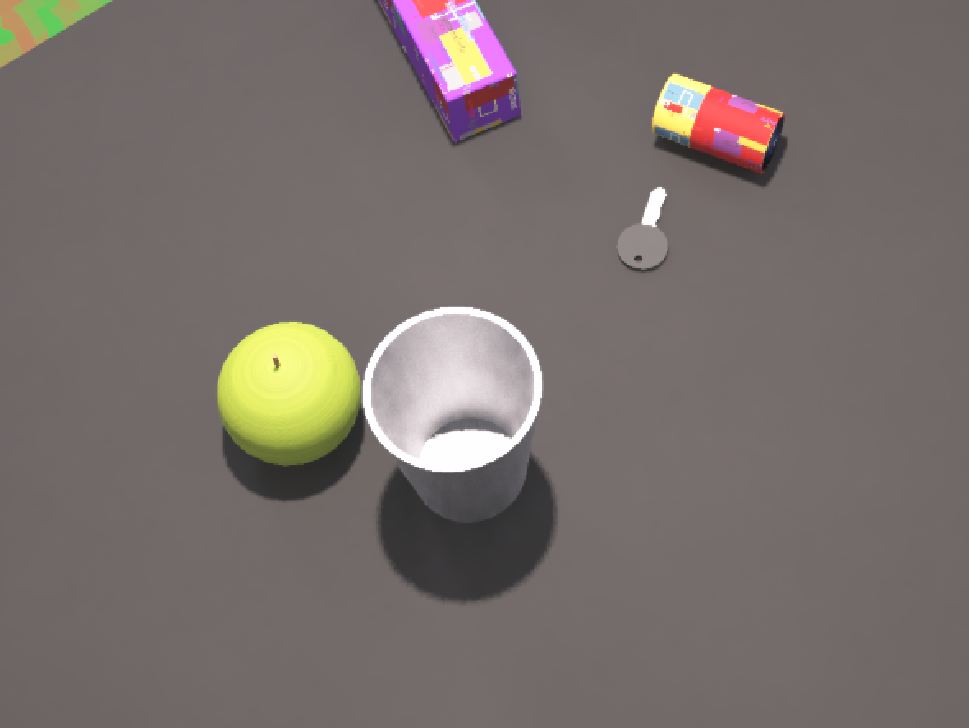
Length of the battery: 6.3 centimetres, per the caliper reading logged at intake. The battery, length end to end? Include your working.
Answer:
Physical span: about 6.3 cm (as stated)
No estimate is needed, so the answer is 6.3 cm.
